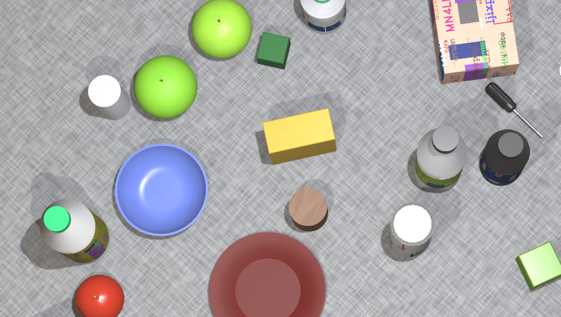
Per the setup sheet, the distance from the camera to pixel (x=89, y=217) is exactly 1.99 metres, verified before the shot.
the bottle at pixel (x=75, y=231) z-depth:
1.96 metres
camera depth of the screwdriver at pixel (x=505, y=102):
2.12 metres
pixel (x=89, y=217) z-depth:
1.99 metres
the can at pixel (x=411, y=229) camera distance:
1.98 metres
